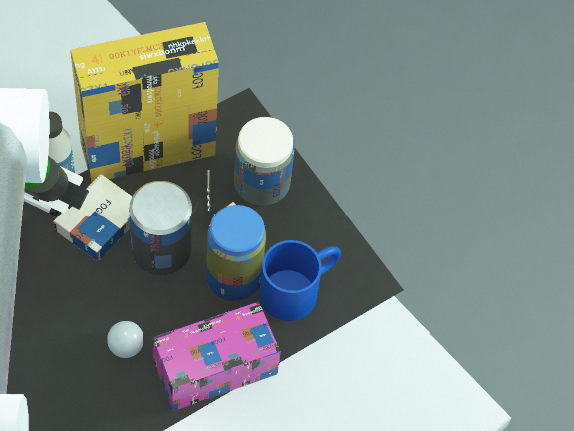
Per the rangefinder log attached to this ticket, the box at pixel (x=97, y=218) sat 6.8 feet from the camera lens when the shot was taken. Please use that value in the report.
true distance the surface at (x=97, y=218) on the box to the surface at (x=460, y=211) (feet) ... 3.6
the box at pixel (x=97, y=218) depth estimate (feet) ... 6.8
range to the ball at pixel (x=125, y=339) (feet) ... 6.4
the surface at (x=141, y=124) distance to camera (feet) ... 6.7
